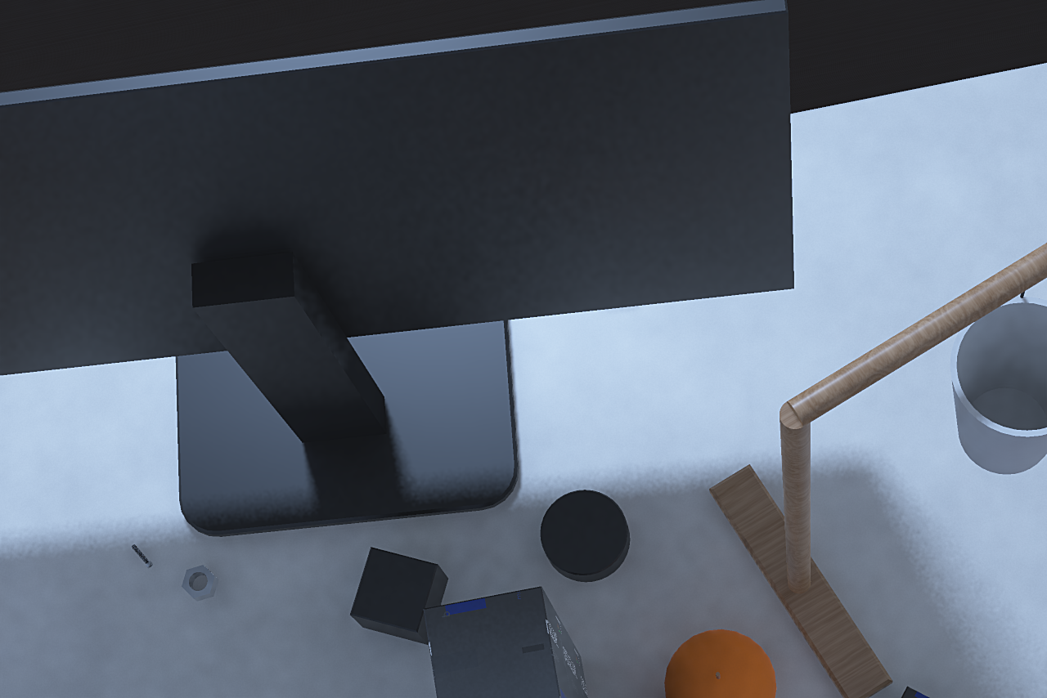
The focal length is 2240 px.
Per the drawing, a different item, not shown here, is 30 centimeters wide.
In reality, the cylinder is 5.4 centimeters wide.
